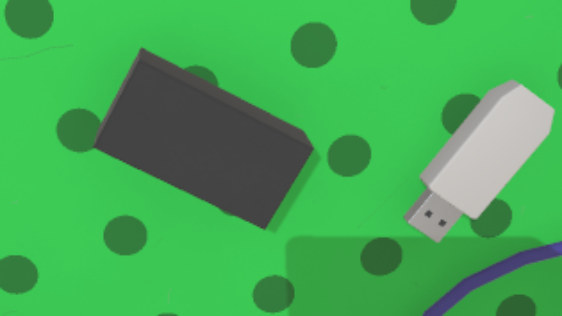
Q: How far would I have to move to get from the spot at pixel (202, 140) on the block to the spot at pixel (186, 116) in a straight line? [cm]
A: 0.8 centimetres.
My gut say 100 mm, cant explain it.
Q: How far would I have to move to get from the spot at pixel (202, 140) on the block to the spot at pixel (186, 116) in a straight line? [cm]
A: 0.8 centimetres.
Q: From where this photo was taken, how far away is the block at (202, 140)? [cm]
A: 19.1 centimetres.
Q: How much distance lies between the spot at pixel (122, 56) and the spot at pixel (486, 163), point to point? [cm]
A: 10.7 centimetres.
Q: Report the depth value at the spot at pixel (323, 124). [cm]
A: 21.2 centimetres.
